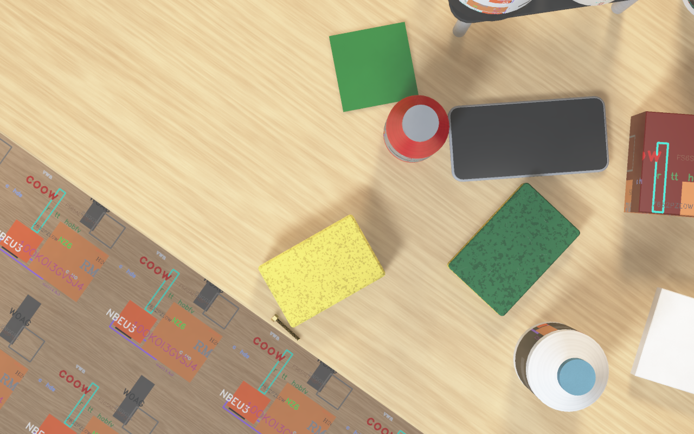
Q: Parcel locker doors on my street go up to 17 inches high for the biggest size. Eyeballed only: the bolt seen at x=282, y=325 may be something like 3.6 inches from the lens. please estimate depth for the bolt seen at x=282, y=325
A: 49.5 inches
